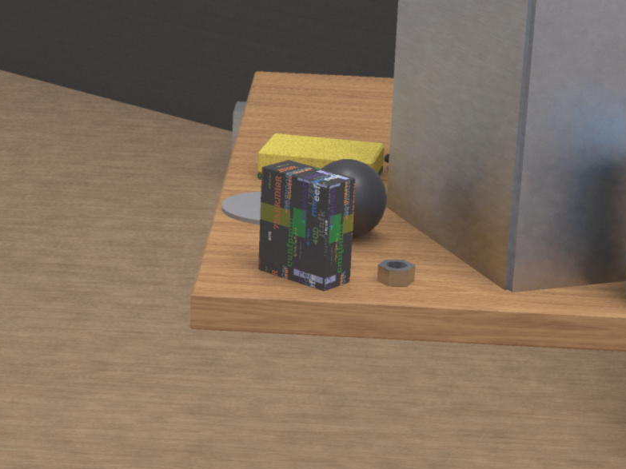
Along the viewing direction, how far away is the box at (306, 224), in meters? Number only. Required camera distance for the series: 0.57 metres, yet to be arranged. 1.37
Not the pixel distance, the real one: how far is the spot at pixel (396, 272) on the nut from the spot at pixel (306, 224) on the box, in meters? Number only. 0.08
